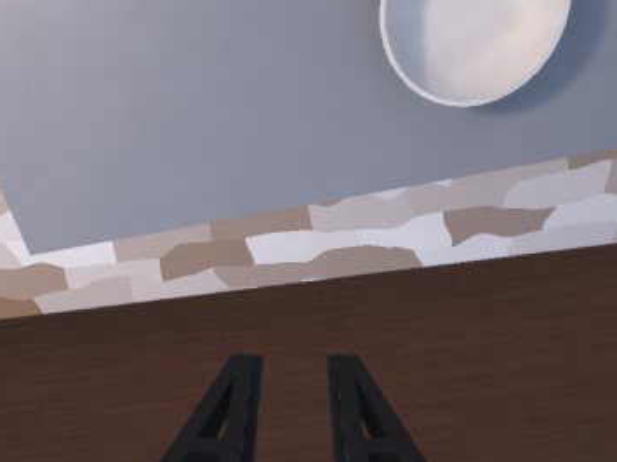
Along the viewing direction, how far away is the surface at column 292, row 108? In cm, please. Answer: approximately 36.3 cm
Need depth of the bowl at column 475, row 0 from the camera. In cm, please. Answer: approximately 33.9 cm
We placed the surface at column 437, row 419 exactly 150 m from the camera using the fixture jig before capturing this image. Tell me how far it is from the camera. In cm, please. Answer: I think there's been a mix-up: it looks like 146.7 cm, not 150 m.
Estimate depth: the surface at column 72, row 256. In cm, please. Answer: approximately 39.9 cm
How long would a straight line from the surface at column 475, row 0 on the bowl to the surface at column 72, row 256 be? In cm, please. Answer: approximately 32.1 cm
